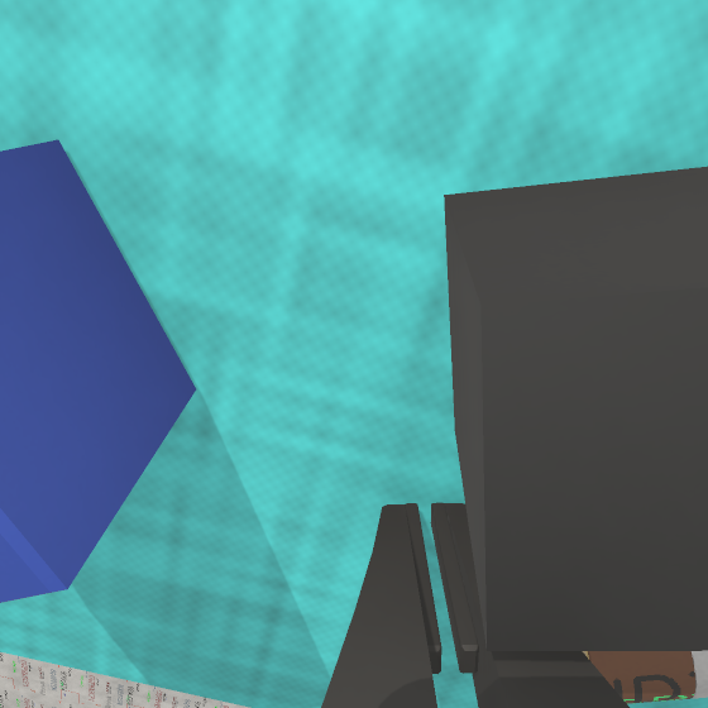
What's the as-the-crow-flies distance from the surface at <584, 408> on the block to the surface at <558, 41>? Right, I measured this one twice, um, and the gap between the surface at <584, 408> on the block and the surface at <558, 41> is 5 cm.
5 cm

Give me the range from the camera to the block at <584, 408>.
About 4.5 cm

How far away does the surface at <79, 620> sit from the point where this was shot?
About 13 cm

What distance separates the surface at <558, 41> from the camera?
About 6.8 cm

